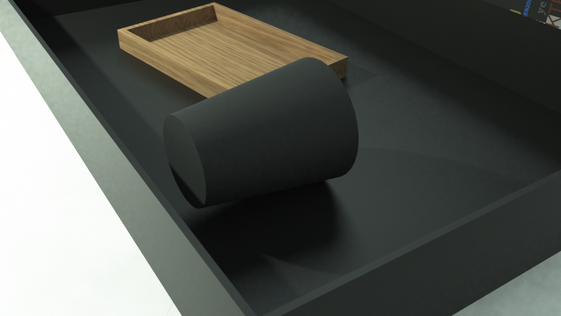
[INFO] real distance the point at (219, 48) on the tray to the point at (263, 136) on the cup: 30 centimeters
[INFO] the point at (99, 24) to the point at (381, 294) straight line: 55 centimeters
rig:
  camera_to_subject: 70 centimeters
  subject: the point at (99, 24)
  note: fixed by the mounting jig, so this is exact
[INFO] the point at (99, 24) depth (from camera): 70 centimeters
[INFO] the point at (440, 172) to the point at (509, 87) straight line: 18 centimeters
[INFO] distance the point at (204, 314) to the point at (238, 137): 11 centimeters
